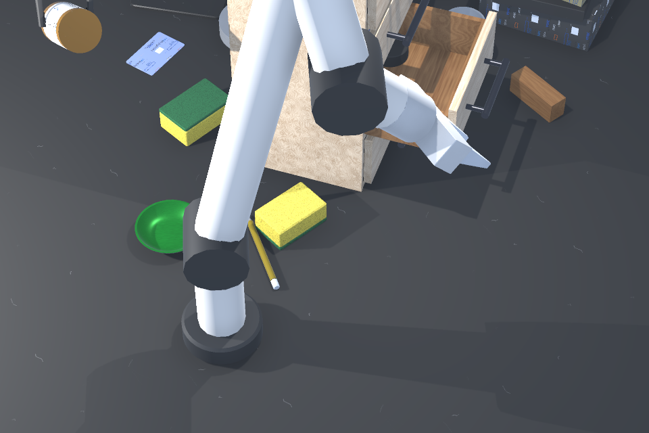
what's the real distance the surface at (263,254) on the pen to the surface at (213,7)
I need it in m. My estimate is 0.53 m.
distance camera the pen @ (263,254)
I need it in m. Around 2.4 m.
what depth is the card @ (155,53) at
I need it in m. Estimated at 2.68 m.
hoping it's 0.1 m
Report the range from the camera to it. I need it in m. The card @ (155,53) sits about 2.68 m away.
